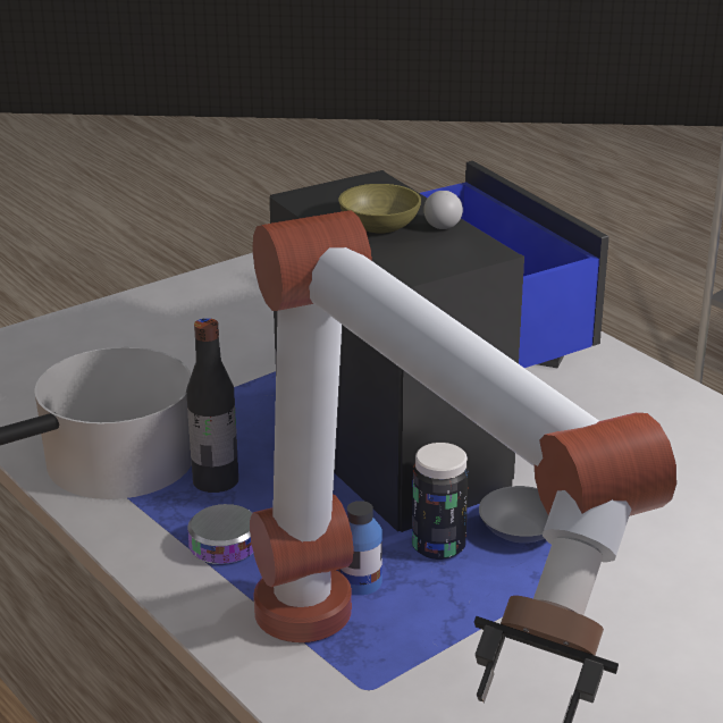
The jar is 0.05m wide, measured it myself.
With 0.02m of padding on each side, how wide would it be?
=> It works out to 0.09m.
